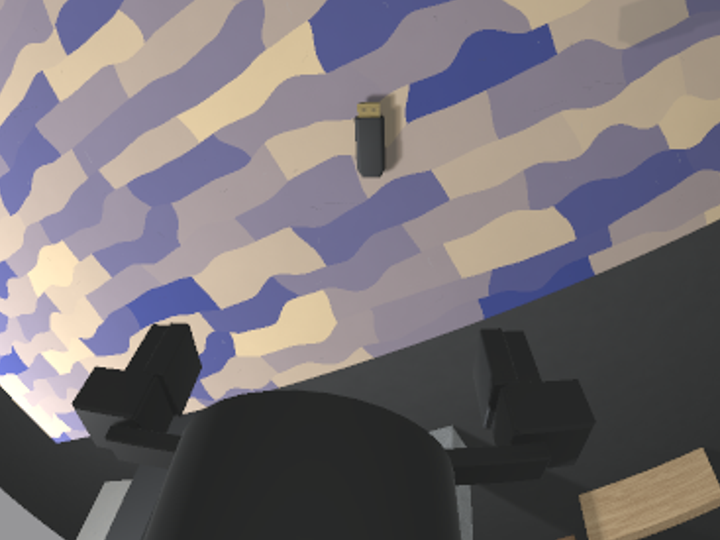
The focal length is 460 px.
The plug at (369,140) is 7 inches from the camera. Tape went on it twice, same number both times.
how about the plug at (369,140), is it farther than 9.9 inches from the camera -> no
